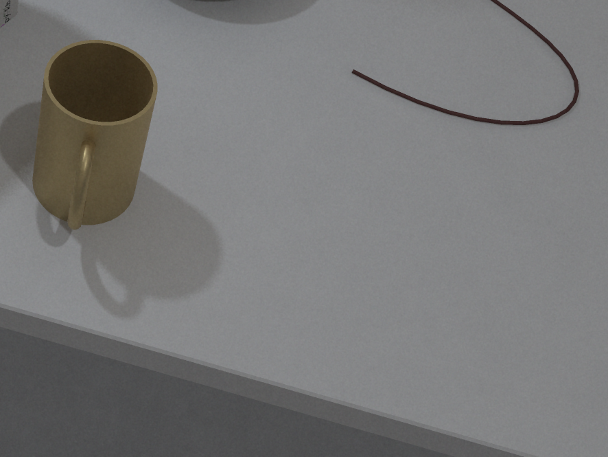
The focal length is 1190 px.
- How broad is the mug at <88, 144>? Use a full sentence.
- The mug at <88, 144> measures 3 inches across.
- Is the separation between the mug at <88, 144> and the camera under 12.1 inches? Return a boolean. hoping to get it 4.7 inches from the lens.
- False
